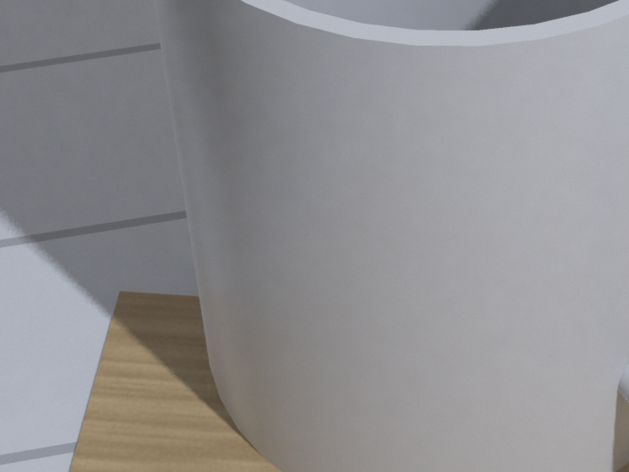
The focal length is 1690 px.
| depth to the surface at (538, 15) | 12.5 in |
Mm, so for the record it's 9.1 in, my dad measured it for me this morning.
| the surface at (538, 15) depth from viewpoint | 9.1 in |
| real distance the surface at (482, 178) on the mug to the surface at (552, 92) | 0.5 in |
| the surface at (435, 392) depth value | 7.6 in |
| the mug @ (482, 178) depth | 6.6 in |
